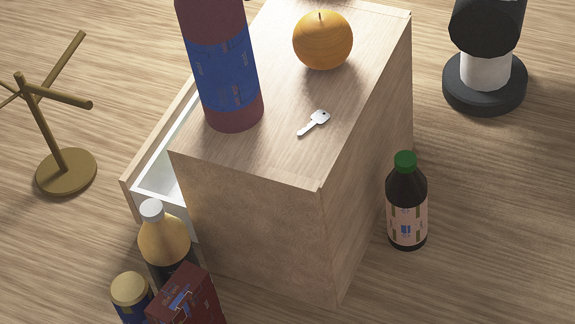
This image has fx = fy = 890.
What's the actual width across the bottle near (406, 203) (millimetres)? 56 millimetres
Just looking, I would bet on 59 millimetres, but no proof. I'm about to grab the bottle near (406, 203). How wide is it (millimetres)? 56 millimetres
